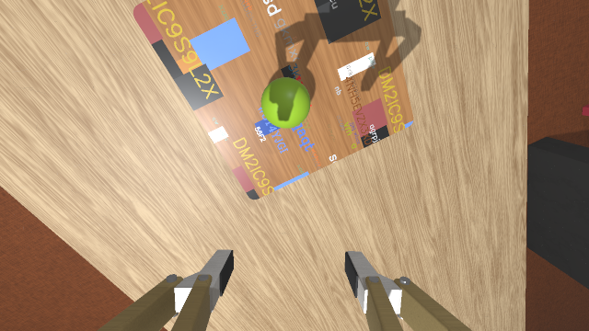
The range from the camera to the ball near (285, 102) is 26.1 centimeters.
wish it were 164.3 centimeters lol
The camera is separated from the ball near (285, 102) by 26.1 centimeters.
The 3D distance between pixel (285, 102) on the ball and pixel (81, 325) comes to 185.2 centimeters.
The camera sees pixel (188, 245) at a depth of 37.9 centimeters.
